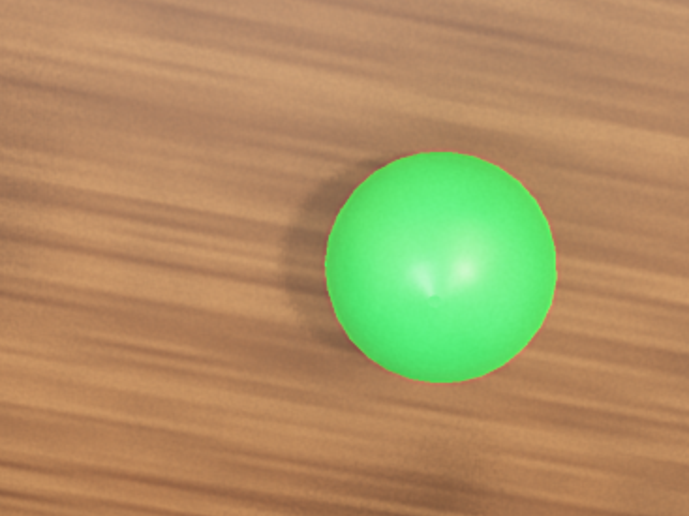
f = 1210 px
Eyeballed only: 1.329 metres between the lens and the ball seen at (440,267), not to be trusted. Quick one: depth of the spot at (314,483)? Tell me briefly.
It's roughly 0.246 metres from the lens.
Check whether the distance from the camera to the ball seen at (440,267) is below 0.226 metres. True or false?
True
